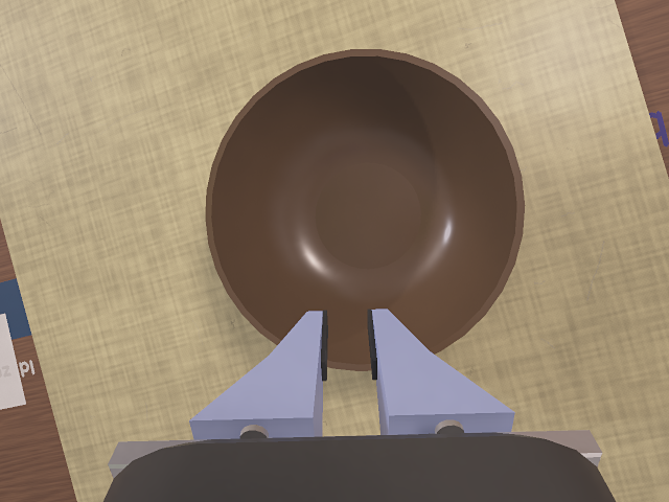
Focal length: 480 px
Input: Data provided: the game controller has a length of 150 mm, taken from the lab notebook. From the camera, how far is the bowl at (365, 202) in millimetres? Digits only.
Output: 247
